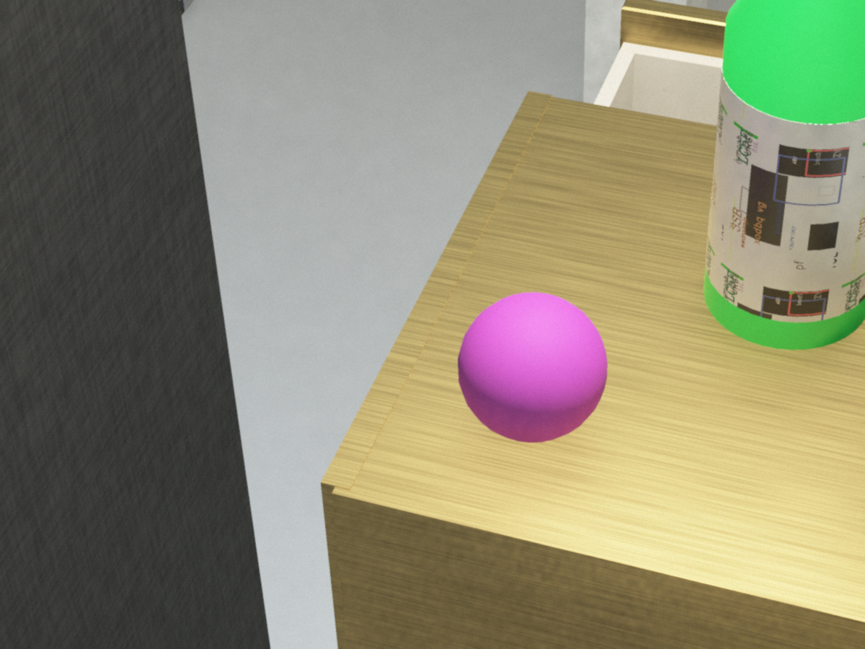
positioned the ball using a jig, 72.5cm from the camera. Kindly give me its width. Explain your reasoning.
Distance from the camera: about 72.5 cm (given)
Edges: (458, 367), (607, 367)
Size in the image = 607 - 458 = 149 px
Focal length: about 1930 px
Physical size = distance from the camera * size in the image / focal length = 72.5 * 149 / 1930 = 5.6 cm
